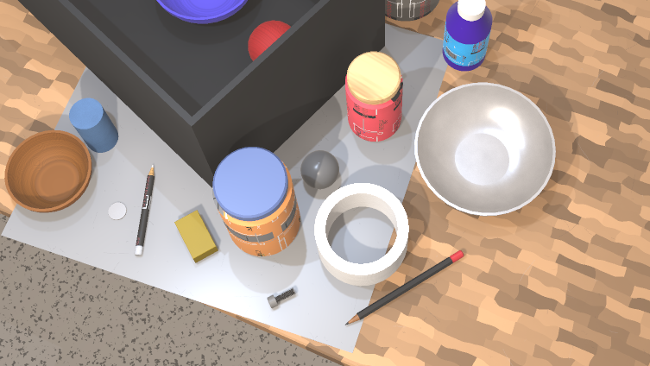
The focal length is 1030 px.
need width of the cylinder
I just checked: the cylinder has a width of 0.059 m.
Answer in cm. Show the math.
Physical size = 5.9 cm (as stated)
So the width is 5.9 cm.
